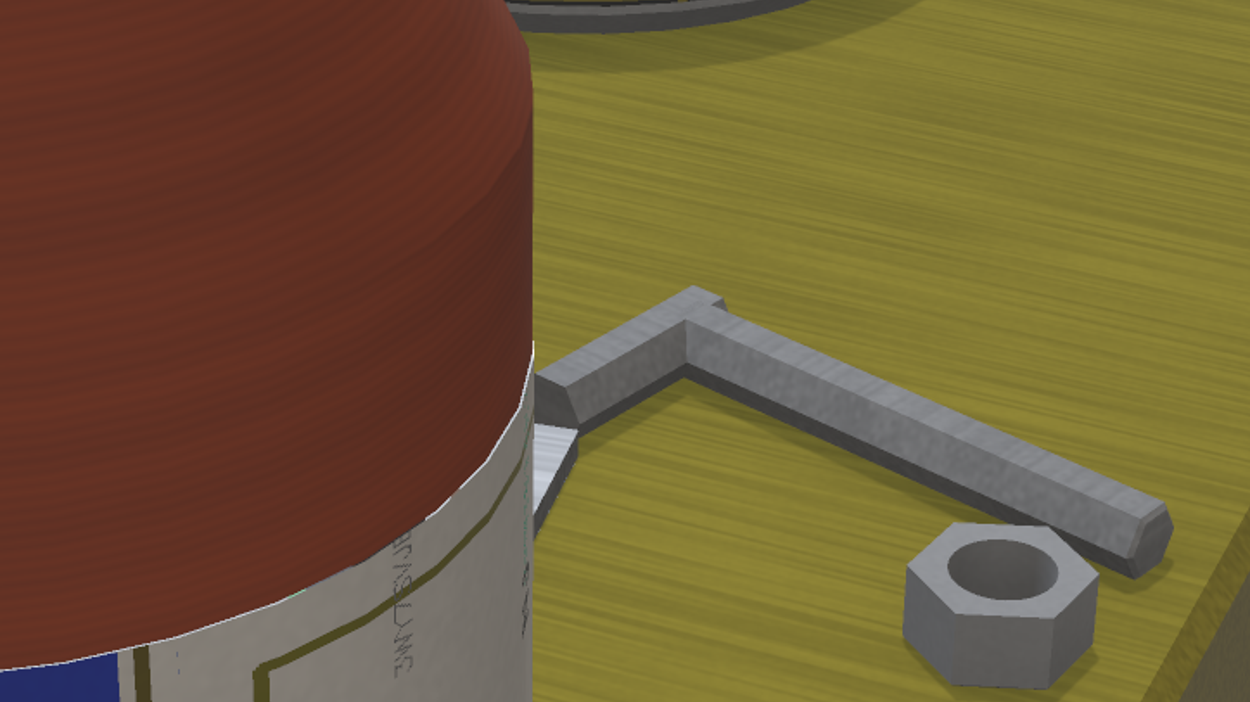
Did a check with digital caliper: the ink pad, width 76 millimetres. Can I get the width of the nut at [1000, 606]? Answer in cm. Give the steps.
Distance from the camera ≈ 30.2 cm
Opposite edges: (905, 601), (1095, 610)
Apparent size = √((1095 − 905)² + (610 − 601)²) = 190 px
Focal length ≈ 3940 px
Actual size = distance from the camera × apparent size ÷ focal length = 30.2 × 190 ÷ 3940 = 1.5 cm
